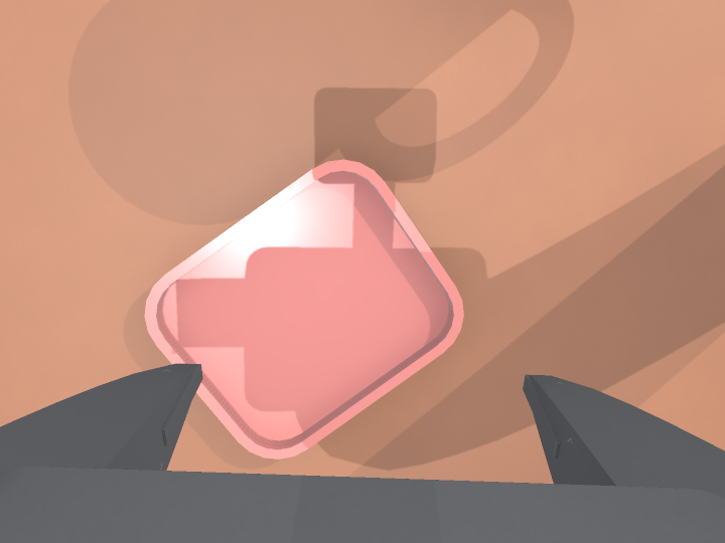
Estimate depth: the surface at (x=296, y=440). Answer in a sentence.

I'd say 21.5 centimetres.

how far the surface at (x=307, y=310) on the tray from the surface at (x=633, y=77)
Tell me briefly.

Somewhere around 16.4 centimetres.

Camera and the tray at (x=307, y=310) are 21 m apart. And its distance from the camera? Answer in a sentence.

About 21 centimetres, going by the photo. Is 21 m a typo?

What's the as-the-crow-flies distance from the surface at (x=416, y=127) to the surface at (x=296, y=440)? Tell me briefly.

Roughly 13.7 centimetres in a straight line.

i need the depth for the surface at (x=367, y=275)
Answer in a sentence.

I'd say 21.1 centimetres.

